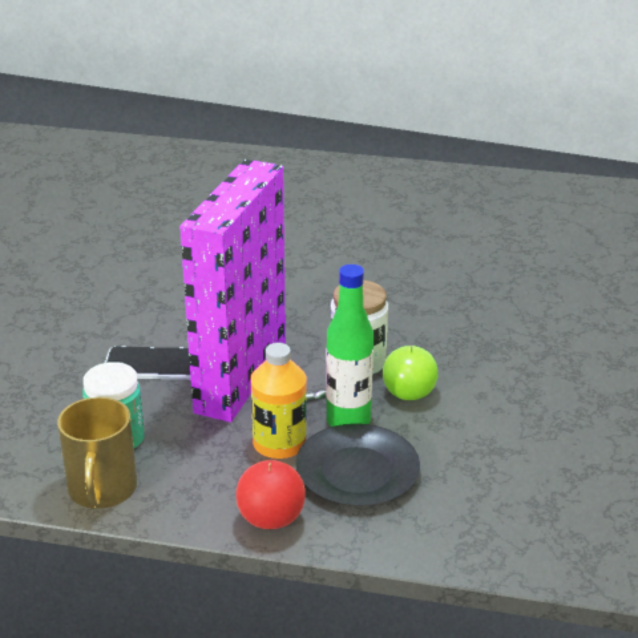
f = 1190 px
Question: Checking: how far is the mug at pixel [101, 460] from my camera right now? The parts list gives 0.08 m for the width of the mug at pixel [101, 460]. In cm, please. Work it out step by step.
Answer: Real span = 8.0 cm (from the question)
Edge pixels: (62, 457), (133, 447)
Span in the image = sqrt((133 - 62)**2 + (457 - 447)**2) = 72 px
Depth = focal length * real span / span in the image = 1190 * 8.0 / 72 = 132.2 cm
